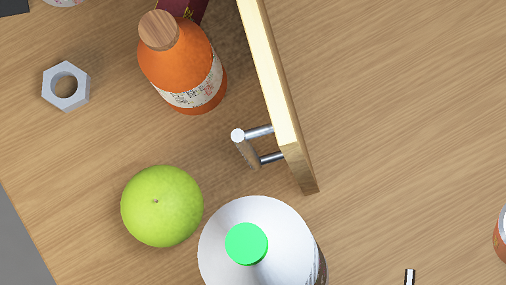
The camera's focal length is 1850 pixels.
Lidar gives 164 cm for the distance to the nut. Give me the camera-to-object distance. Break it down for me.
Depth = 164.0 cm, as given
There's nothing to calculate: the depth is 164.0 cm.
